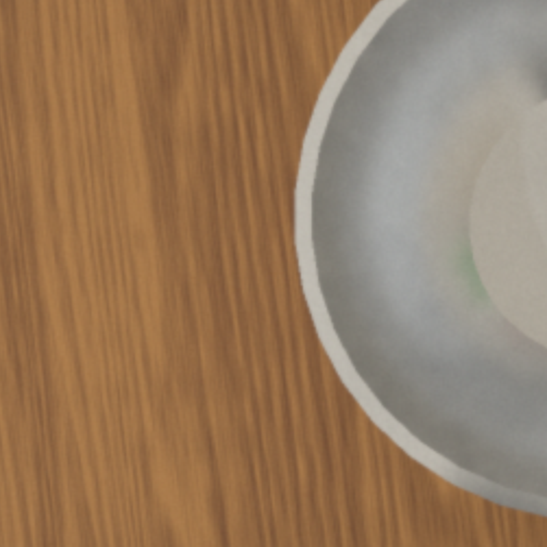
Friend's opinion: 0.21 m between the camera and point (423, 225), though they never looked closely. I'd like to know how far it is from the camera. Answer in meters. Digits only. 0.195
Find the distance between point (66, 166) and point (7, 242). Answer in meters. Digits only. 0.023
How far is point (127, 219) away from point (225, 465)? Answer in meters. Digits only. 0.057
